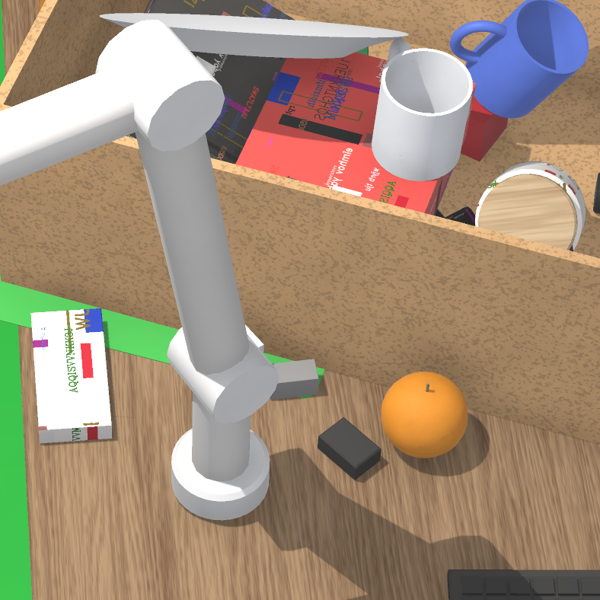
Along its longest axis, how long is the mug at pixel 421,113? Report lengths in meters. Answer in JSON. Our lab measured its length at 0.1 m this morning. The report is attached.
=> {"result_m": 0.1}
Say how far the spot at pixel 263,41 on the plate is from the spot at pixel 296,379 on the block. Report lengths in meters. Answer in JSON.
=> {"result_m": 0.3}
